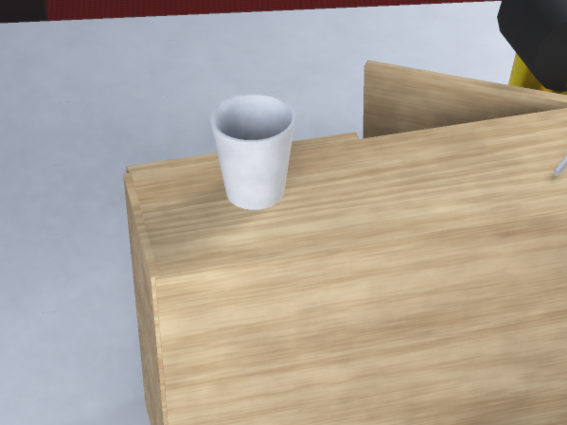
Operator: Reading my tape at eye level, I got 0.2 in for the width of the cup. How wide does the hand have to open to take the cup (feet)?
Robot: 0.2 in can't be right. It looks like about 0.2 ft.
